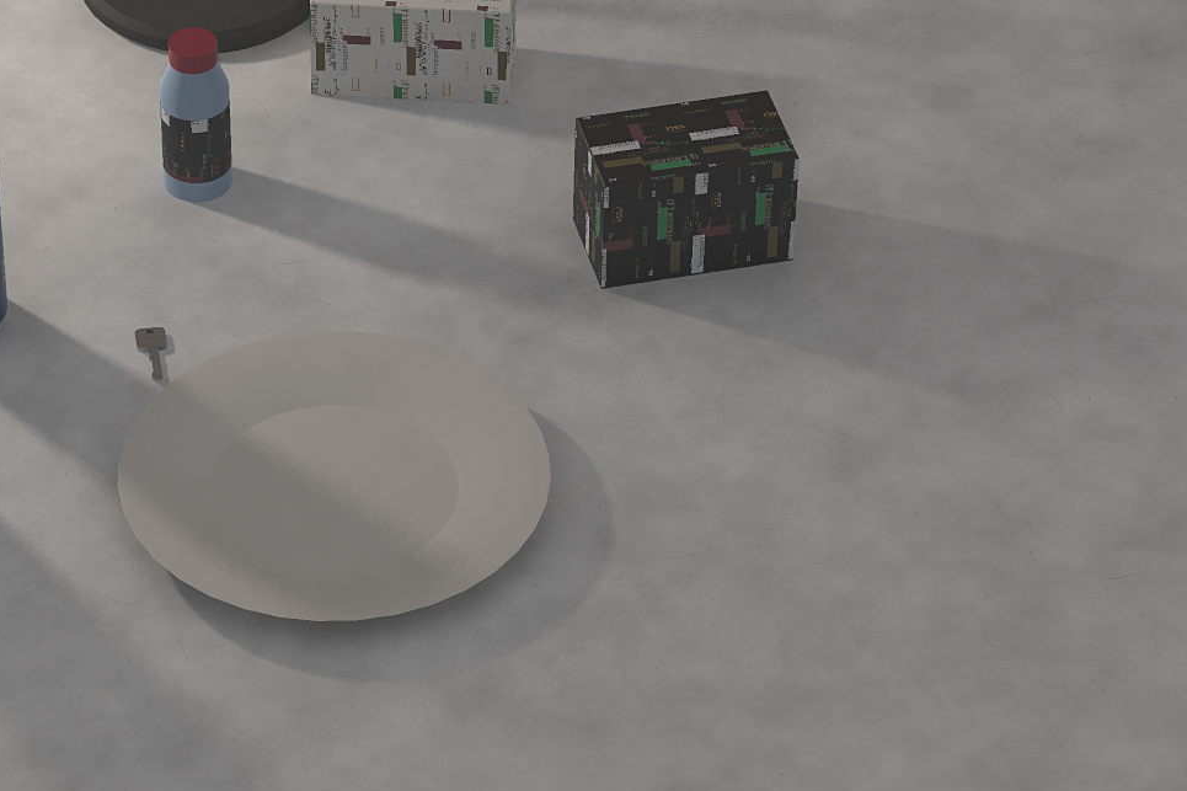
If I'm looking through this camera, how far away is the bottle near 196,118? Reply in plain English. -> It's roughly 2.96 m from the lens.
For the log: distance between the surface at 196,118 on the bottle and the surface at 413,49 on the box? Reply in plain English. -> They're about 0.17 m apart.
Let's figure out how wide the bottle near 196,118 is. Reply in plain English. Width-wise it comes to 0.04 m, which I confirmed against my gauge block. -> From what you told me, 0.04 m.
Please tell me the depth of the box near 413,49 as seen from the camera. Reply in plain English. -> The depth is 2.94 m.
